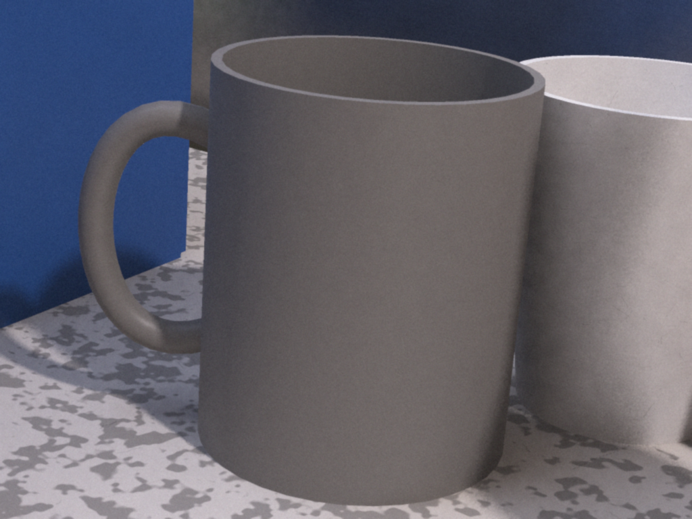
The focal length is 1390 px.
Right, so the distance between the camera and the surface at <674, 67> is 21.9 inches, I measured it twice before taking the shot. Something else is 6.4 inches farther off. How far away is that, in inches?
28.3
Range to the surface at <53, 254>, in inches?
23.4
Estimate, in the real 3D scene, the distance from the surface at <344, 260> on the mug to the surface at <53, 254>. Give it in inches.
8.2
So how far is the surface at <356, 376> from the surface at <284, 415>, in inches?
1.1
